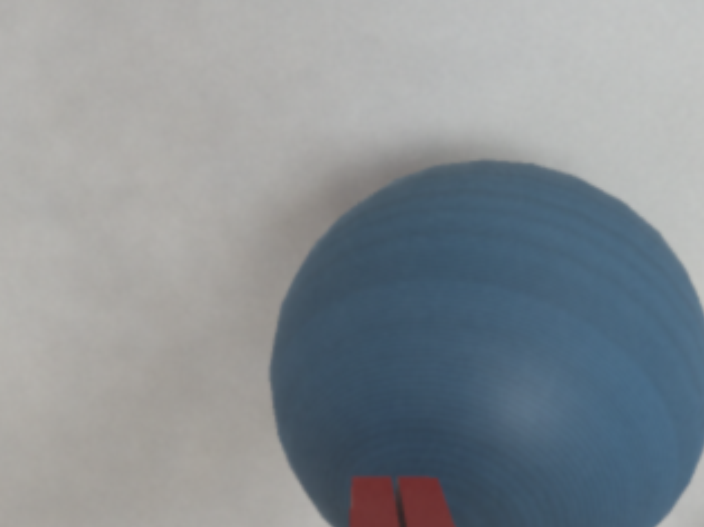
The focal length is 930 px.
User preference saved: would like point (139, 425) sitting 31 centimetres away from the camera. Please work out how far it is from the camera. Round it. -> 23 centimetres
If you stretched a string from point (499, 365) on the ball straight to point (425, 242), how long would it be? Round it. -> 2 centimetres
